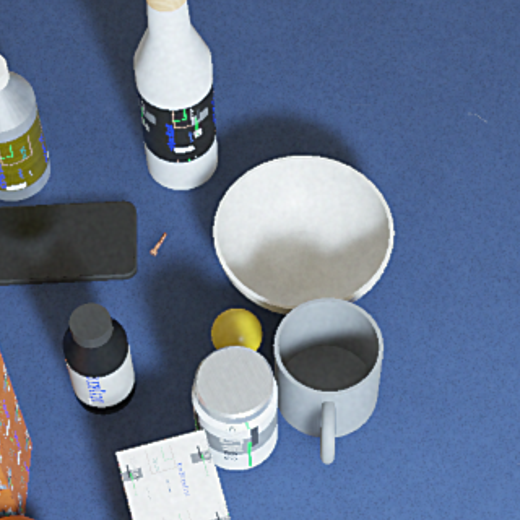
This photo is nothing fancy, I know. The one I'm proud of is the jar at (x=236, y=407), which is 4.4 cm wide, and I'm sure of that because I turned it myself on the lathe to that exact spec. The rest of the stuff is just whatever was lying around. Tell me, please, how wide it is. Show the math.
Physical size ≈ 4.4 cm (as stated)
There's nothing to calculate: the width is 4.4 cm.
